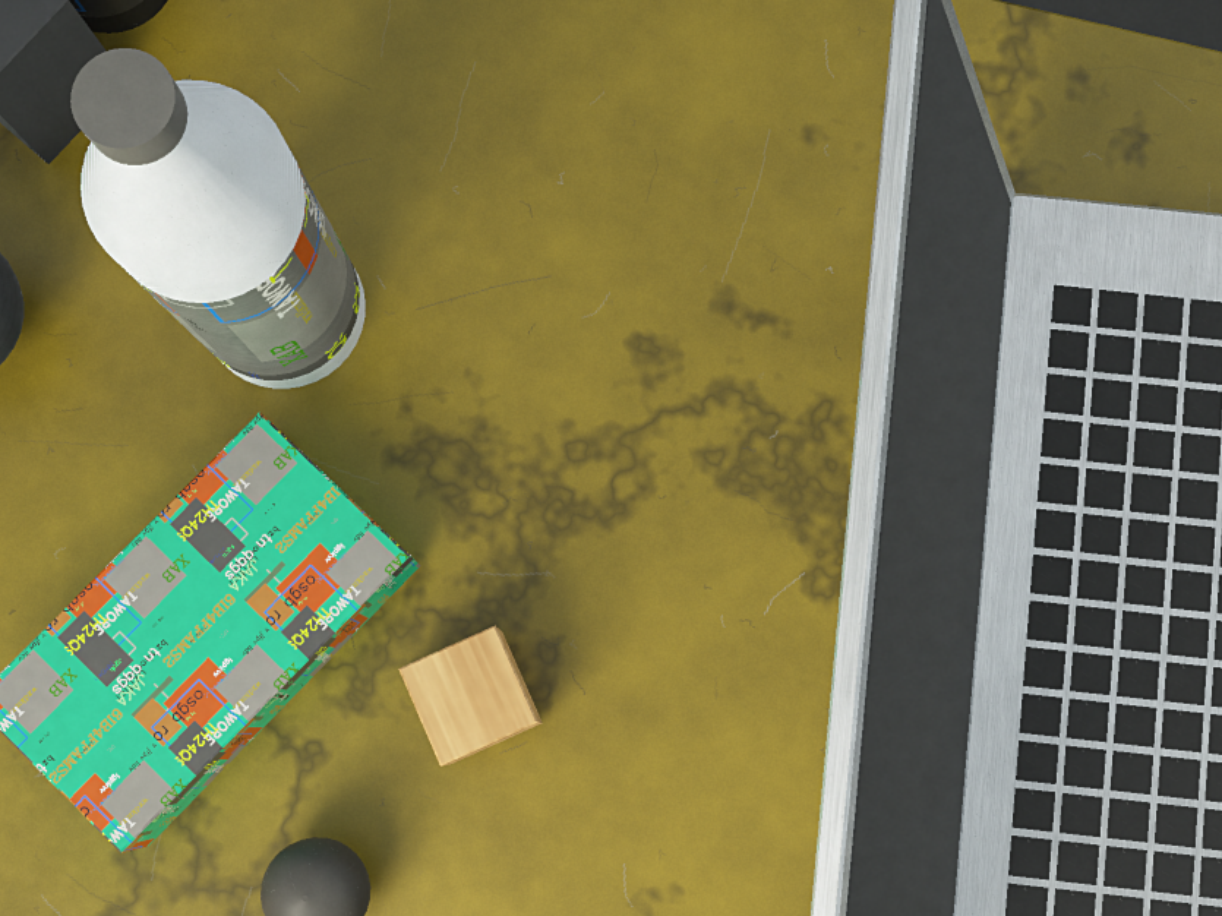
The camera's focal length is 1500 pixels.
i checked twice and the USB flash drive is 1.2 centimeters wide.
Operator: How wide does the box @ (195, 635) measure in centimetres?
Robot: The width of the box @ (195, 635) is 9 centimeters.
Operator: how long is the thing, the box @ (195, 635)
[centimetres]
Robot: The true length of the box @ (195, 635), not its pixel size, is 16 centimeters.
